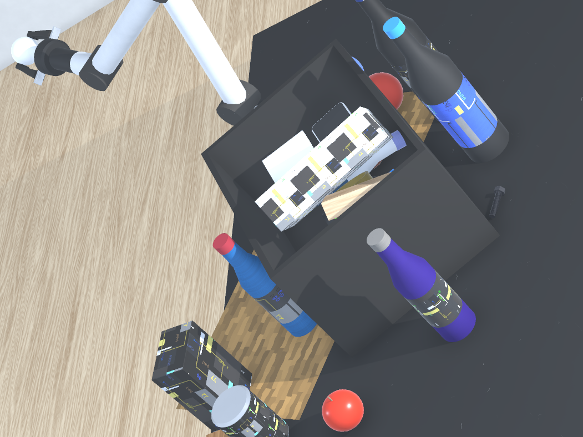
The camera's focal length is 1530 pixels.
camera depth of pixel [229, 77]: 2.71 meters
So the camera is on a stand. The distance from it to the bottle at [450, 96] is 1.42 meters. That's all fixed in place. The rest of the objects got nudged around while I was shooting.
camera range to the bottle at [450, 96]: 1.42 meters
